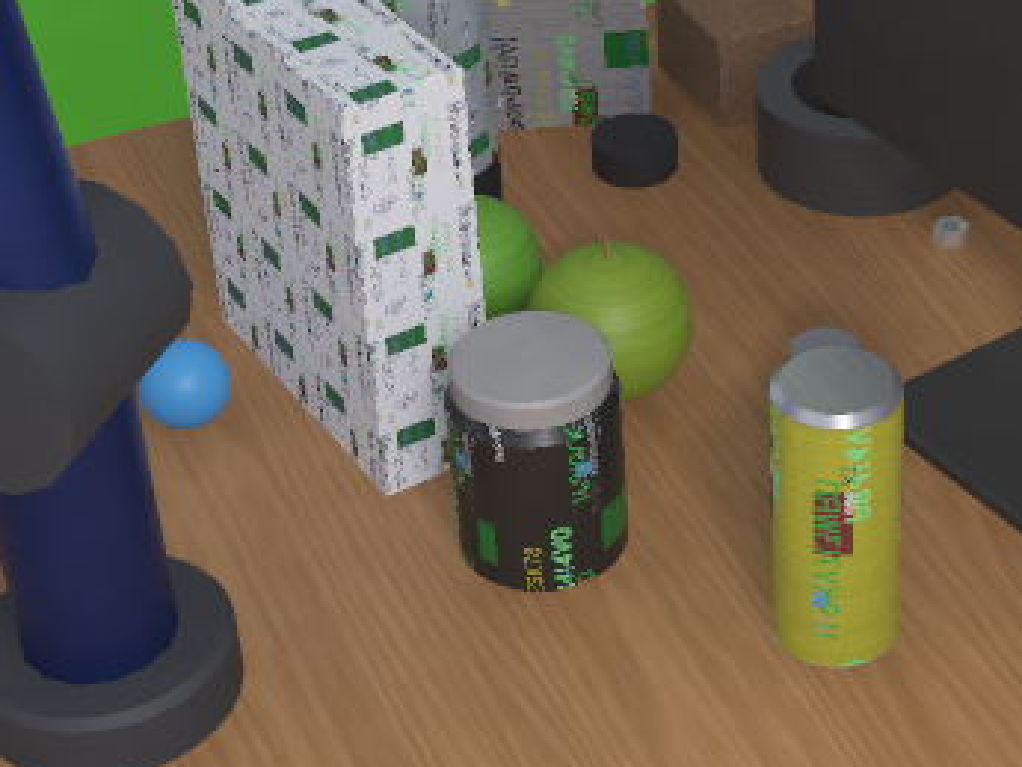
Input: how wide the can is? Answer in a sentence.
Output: The span of the can from edge to edge is 51 millimetres.
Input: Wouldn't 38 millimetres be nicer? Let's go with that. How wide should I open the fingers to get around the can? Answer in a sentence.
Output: The can measures 51 millimetres across.
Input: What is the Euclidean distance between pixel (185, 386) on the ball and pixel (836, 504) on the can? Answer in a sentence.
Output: Measured point to point, pixel (185, 386) on the ball and pixel (836, 504) on the can are 343 millimetres apart.
